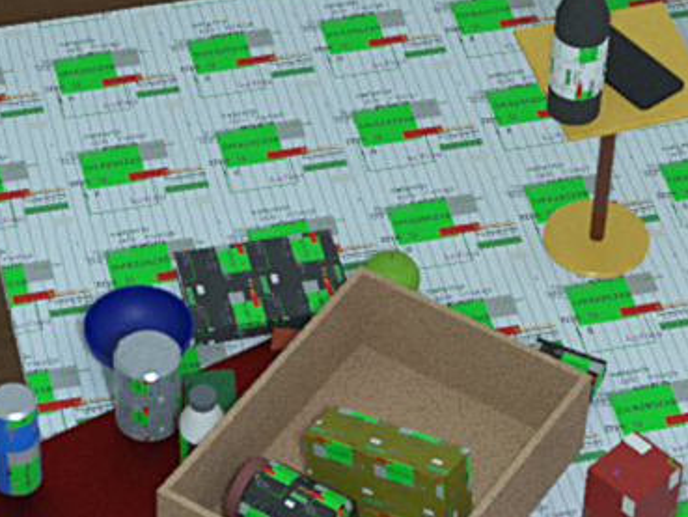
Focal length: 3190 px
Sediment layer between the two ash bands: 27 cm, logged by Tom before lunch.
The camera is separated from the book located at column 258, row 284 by 371 cm.
